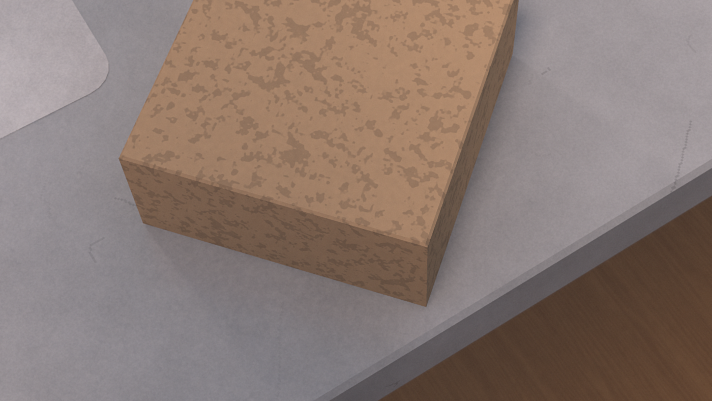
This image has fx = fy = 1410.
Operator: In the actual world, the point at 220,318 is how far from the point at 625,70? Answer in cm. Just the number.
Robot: 16
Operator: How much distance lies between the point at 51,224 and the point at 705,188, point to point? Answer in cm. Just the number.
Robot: 21.7
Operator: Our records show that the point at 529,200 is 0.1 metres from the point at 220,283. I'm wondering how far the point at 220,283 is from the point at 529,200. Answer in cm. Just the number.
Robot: 10
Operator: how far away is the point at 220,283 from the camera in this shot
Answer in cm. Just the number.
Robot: 43.3
